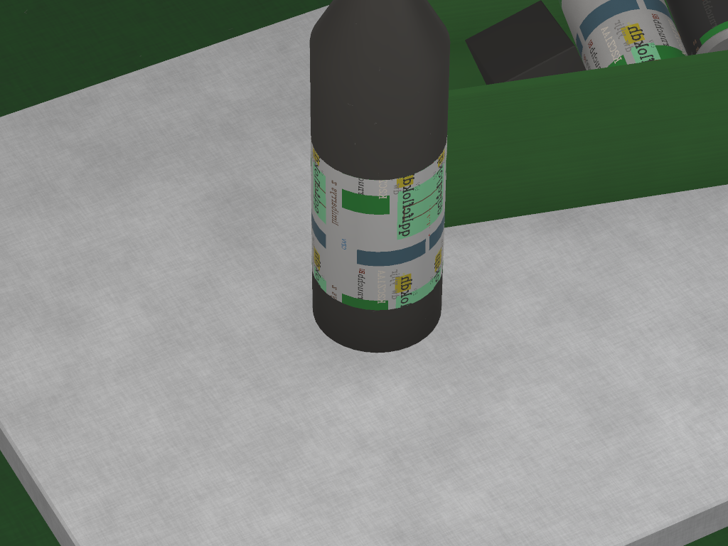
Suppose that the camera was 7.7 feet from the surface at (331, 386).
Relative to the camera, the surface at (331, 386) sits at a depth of 7.7 feet.
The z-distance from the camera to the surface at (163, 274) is 8 feet.
